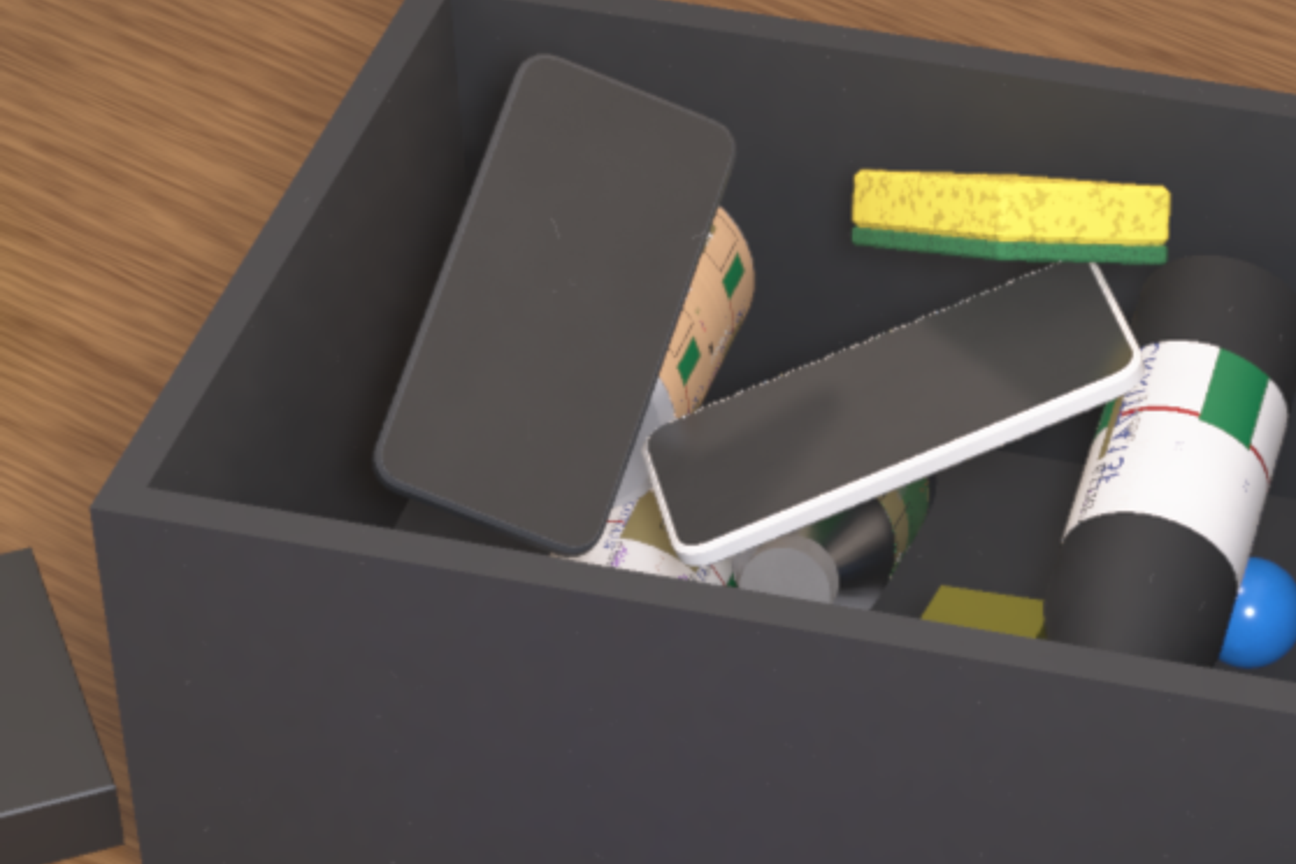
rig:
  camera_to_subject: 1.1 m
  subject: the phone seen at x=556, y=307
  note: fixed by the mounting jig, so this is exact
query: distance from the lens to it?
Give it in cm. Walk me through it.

Depth: about 110.0 cm (your figure)
There's nothing to calculate: the depth is 110.0 cm.
